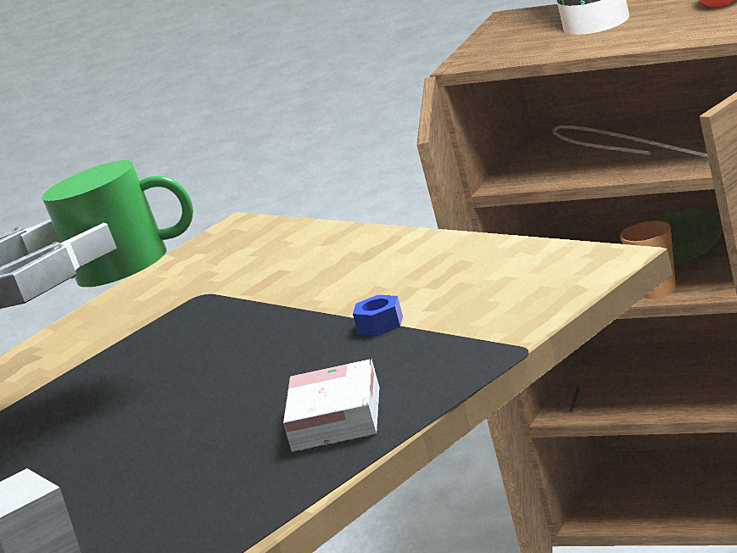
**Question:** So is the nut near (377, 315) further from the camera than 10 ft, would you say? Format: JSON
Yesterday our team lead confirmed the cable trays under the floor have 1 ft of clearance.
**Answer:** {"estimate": false}

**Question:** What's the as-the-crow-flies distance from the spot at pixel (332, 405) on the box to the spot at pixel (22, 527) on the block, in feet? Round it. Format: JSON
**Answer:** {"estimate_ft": 1}

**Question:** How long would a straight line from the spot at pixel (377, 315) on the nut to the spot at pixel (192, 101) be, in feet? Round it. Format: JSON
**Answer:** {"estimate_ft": 12}

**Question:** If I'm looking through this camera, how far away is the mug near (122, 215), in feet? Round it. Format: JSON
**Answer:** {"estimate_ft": 7}

